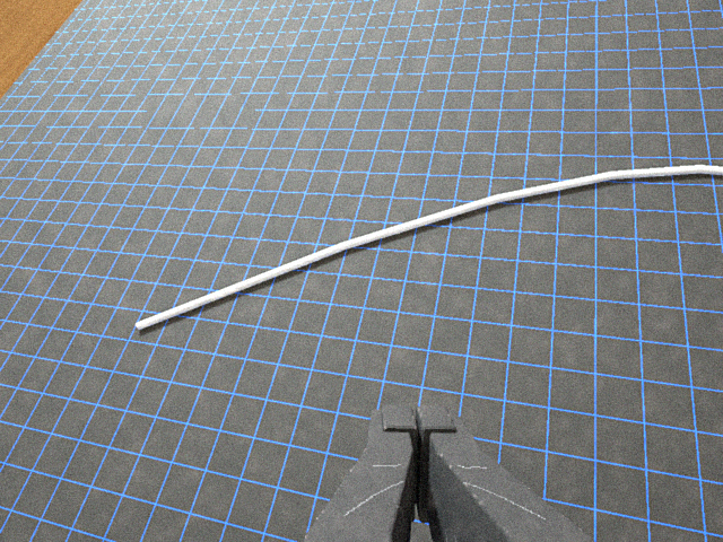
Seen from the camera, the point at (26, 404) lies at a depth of 21.1 centimeters.
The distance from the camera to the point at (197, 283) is 22.6 centimeters.
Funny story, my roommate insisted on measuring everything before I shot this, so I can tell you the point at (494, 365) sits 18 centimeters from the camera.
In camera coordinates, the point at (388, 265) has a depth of 21.1 centimeters.
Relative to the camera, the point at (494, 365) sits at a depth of 18 centimeters.
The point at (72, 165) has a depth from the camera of 29.2 centimeters.
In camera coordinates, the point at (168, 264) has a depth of 23.7 centimeters.
